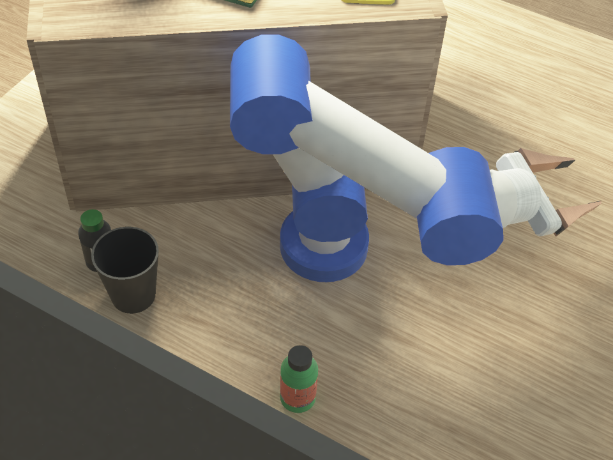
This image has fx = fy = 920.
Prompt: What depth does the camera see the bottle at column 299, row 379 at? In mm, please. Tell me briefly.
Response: I'd say 1141 mm.

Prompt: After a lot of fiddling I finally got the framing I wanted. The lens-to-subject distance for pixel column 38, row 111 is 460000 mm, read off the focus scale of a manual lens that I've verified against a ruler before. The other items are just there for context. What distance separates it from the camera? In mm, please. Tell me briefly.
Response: It looks closer to 1530 mm, so I'd double-check that 460000 mm.

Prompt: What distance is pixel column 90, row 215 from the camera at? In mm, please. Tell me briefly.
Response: It's roughly 1272 mm from the lens.

